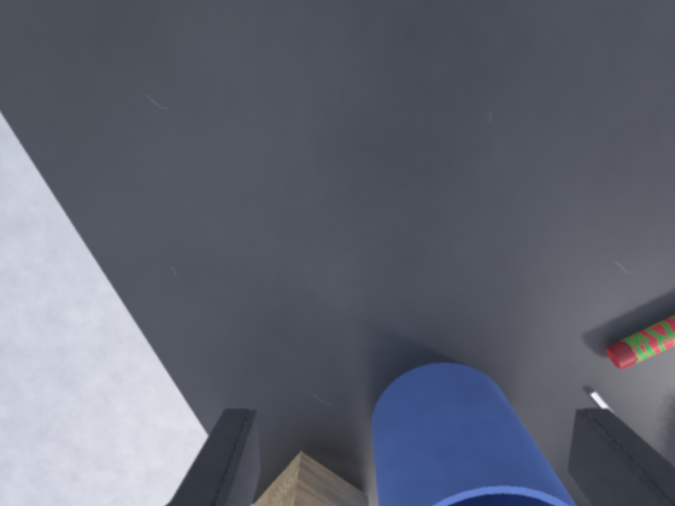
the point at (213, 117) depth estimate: 9 inches.
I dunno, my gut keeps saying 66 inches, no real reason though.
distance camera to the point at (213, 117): 9 inches.
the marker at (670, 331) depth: 9 inches.
